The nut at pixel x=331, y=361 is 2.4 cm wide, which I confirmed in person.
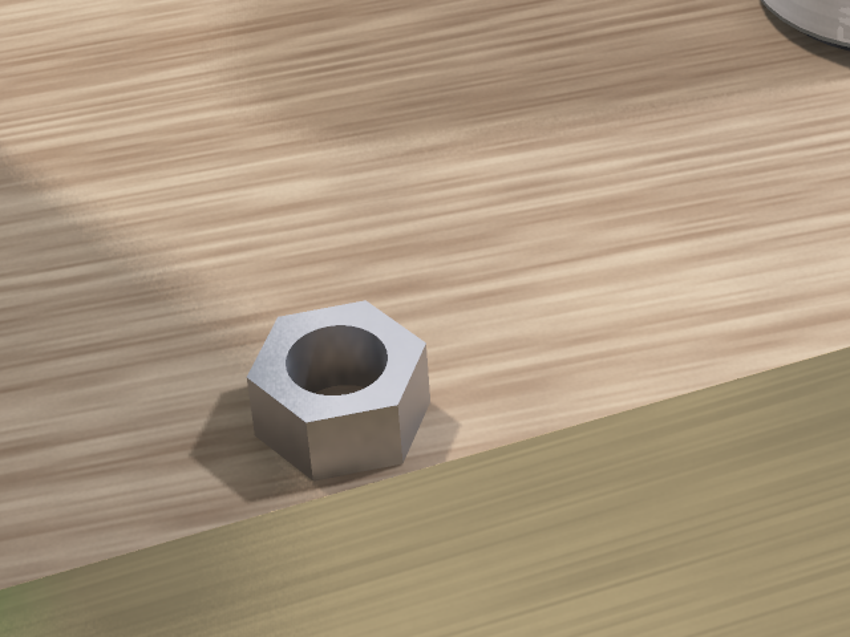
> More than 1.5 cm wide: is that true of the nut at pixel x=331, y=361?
Yes.
